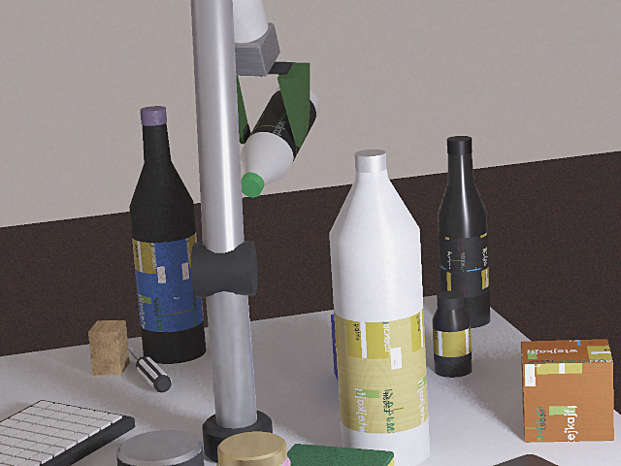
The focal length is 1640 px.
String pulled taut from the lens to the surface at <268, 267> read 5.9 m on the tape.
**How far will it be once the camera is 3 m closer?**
2.9 m

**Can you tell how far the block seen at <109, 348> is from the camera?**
approximately 2.1 m

